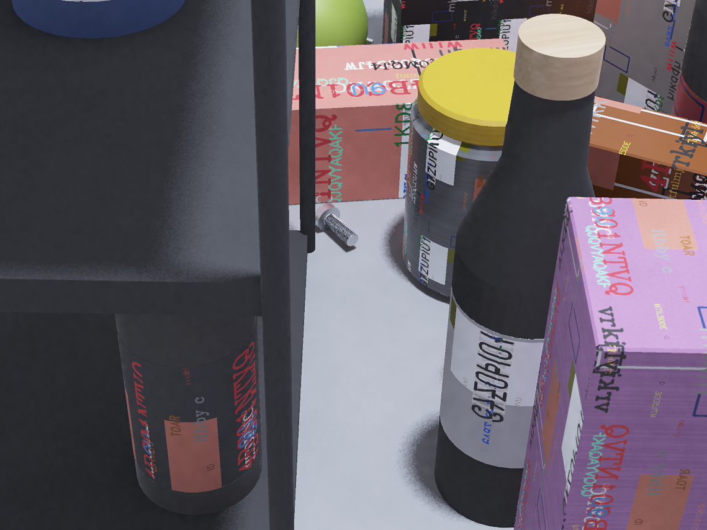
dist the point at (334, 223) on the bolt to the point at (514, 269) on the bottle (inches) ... 10
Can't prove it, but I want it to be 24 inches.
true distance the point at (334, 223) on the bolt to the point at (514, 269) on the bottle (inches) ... 10
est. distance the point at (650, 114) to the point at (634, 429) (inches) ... 8
